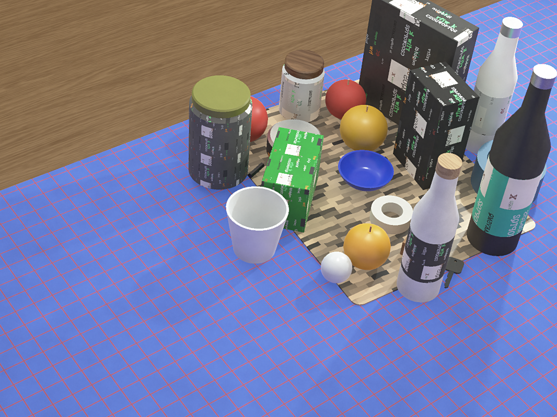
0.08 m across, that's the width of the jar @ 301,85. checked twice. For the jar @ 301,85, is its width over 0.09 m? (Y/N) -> N
